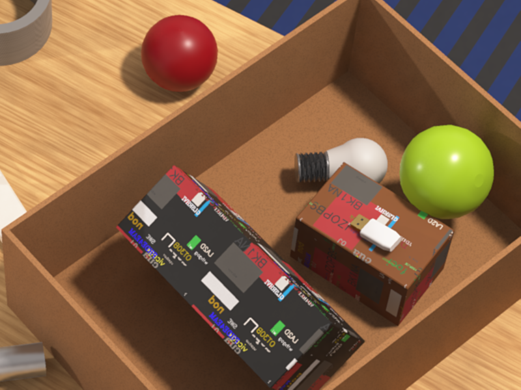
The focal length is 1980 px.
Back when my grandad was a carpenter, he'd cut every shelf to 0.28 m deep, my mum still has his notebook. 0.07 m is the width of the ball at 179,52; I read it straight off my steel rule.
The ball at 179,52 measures 0.07 m across.
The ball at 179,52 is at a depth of 1.8 m.
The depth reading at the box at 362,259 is 1.67 m.
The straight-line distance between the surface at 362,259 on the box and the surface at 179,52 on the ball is 0.27 m.
